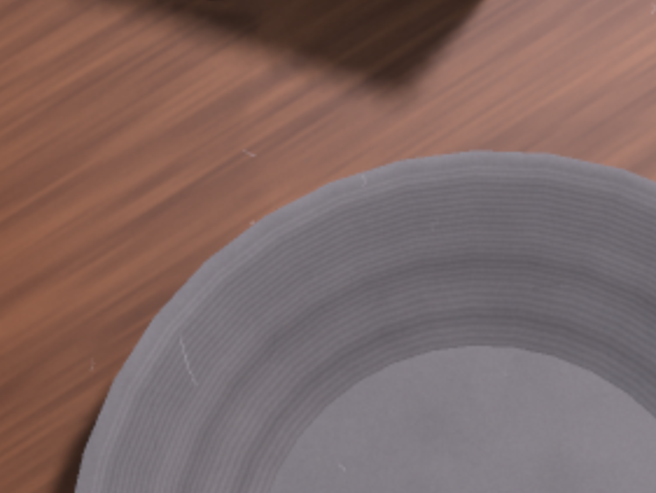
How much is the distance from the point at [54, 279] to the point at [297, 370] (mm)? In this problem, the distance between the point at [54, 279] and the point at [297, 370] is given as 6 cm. 60 millimetres
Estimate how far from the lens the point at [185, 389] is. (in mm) approx. 316 millimetres
